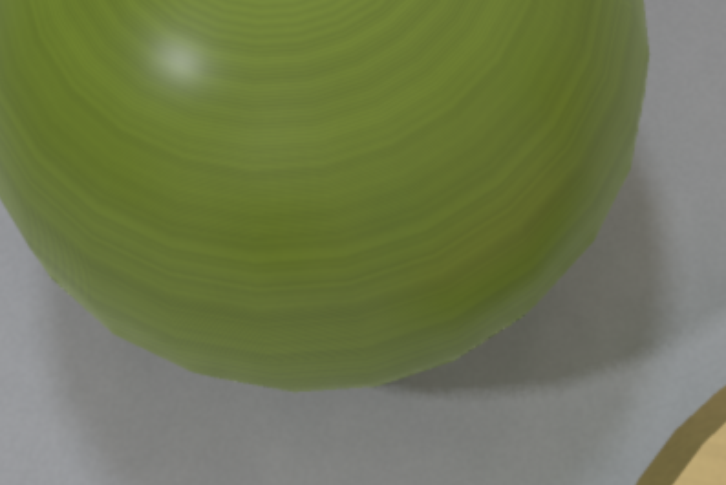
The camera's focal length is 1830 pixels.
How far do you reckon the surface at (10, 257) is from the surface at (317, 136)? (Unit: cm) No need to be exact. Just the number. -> 9
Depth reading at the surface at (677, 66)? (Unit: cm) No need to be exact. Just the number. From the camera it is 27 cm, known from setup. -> 27
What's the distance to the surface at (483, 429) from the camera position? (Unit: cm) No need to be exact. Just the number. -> 25
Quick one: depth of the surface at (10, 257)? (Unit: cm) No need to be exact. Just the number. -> 27
